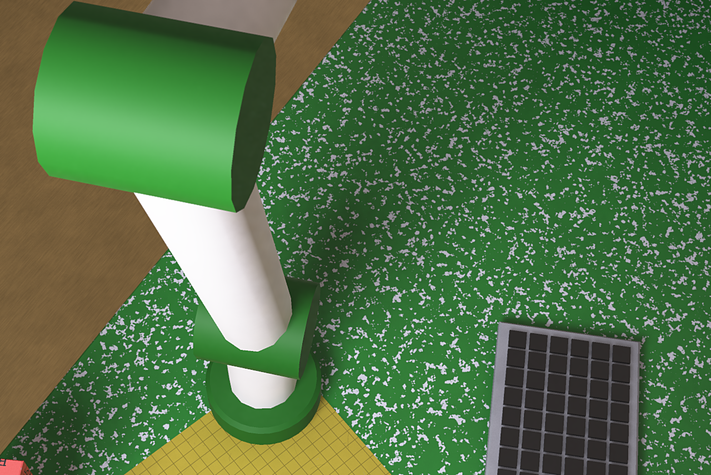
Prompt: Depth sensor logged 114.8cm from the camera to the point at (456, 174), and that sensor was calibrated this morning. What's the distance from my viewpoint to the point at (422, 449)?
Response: Around 100cm.

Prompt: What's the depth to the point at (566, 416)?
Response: Around 100.5cm.

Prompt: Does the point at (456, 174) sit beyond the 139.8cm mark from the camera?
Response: No.

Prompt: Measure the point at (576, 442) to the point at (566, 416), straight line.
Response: Around 2.5cm.

